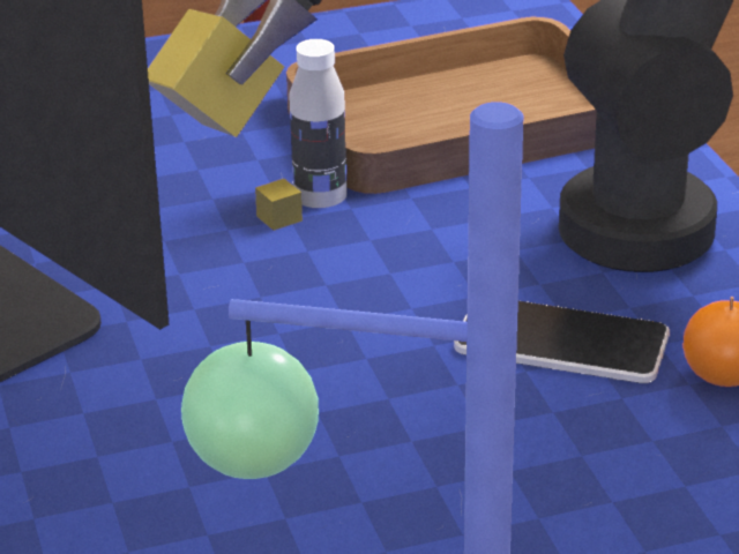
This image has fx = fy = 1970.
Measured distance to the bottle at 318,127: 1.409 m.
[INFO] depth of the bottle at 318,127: 1.409 m.
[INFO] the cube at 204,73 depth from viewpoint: 1.208 m.
